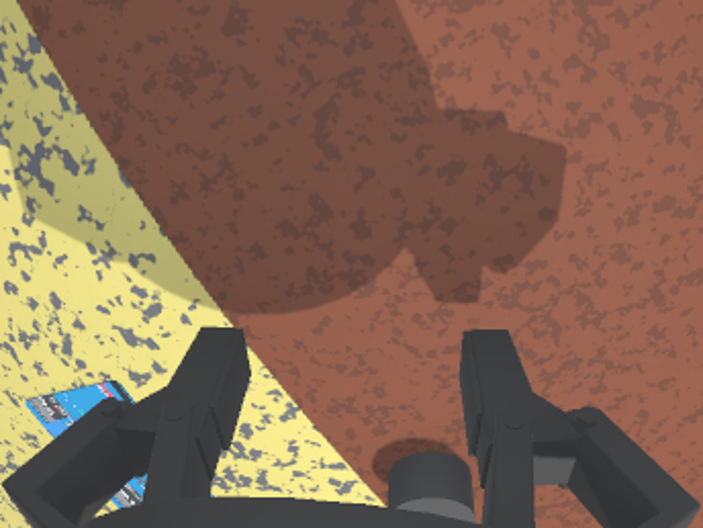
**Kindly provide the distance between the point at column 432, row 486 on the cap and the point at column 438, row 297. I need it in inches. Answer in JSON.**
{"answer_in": 2.5}

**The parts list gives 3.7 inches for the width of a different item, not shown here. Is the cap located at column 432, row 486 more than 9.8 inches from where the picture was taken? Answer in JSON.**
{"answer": false}

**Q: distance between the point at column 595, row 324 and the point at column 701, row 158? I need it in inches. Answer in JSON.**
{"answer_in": 2.2}

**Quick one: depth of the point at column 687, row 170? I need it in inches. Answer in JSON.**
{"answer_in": 4.9}

